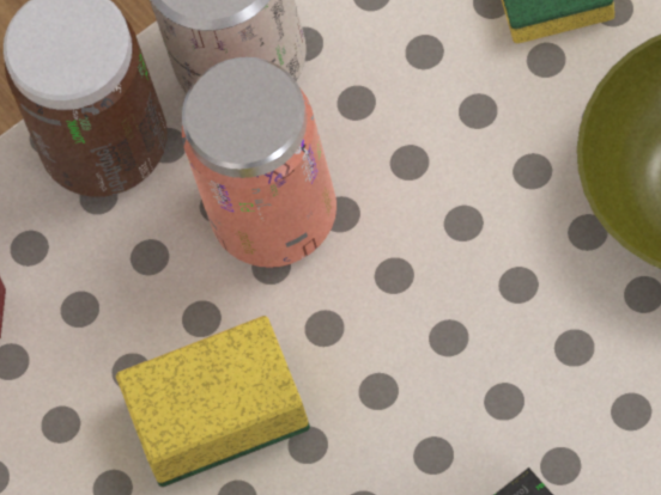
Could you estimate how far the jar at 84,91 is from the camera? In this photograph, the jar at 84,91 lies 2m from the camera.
2m
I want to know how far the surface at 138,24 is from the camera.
3.13m
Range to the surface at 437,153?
2.09m
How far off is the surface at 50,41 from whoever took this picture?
2.01m
